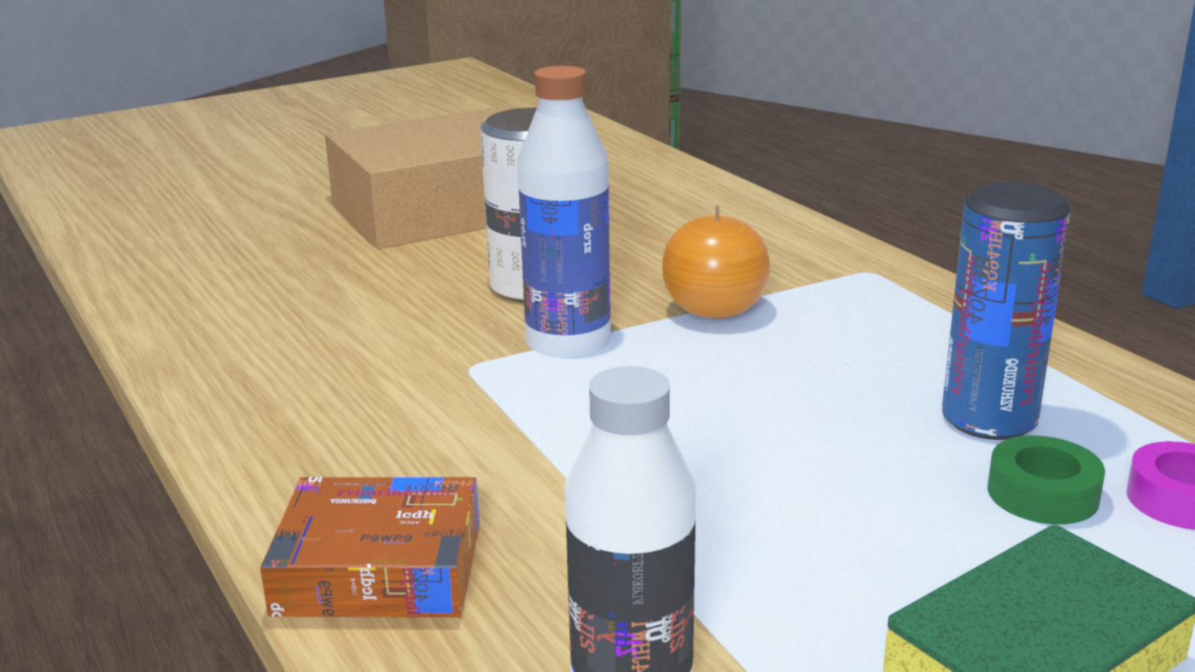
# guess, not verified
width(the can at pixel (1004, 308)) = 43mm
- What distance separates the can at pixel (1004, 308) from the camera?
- 675mm
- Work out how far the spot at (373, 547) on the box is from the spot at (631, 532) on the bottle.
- 158mm
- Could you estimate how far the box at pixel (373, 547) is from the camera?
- 582mm
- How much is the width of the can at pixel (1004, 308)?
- 52mm
